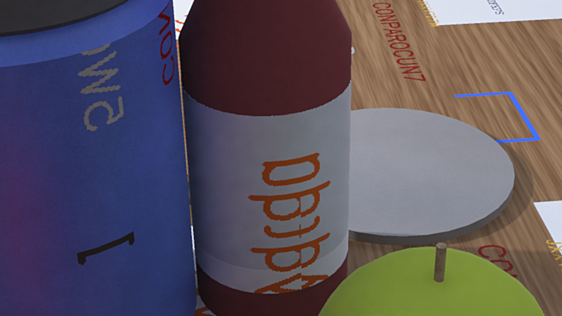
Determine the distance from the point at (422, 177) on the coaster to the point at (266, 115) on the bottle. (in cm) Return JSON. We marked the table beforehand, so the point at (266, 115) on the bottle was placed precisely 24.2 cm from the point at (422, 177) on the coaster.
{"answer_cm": 24.2}
